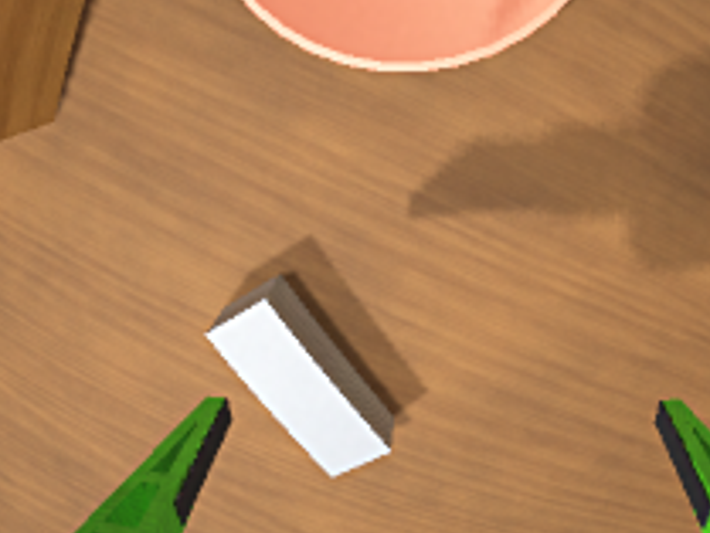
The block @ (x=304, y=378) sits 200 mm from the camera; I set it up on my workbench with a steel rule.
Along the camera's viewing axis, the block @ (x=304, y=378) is 200 mm out.
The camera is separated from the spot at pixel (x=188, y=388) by 235 mm.
